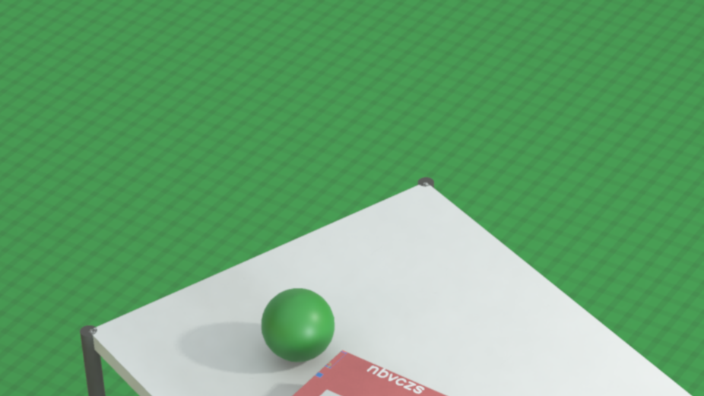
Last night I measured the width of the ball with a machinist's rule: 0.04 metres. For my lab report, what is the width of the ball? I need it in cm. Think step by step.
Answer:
Actual span ≈ 4.0 cm, as given
Answer: 4.0 cm
